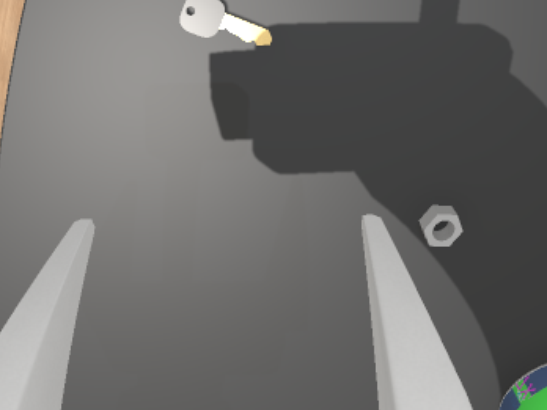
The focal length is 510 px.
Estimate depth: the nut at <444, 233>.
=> 0.264 m
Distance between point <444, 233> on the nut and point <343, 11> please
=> 0.128 m
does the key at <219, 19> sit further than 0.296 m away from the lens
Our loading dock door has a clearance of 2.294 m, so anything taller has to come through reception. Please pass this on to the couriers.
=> No
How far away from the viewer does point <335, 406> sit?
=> 0.332 m
